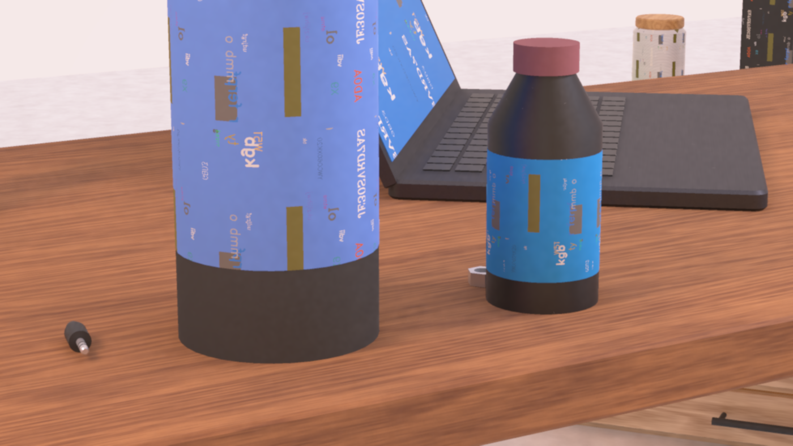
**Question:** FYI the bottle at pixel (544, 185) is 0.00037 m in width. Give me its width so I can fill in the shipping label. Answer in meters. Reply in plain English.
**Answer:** About 0.052 m, going by the photo. Is 0.00037 m a typo?

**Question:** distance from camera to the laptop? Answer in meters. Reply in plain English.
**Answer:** Its depth is about 1.155 m.

